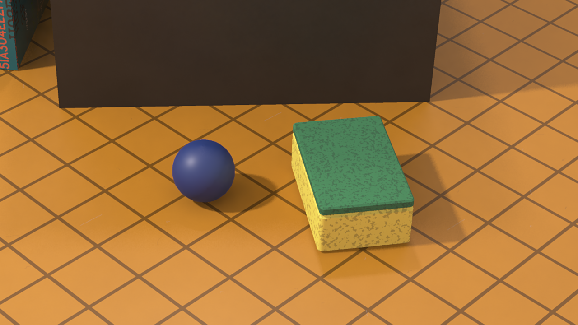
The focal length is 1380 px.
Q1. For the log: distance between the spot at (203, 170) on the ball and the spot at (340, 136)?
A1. 9 centimetres

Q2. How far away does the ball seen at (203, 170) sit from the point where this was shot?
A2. 85 centimetres

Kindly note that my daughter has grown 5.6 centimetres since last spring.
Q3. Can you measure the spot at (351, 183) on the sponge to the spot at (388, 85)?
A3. 14 centimetres

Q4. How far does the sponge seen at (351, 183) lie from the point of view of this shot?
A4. 84 centimetres

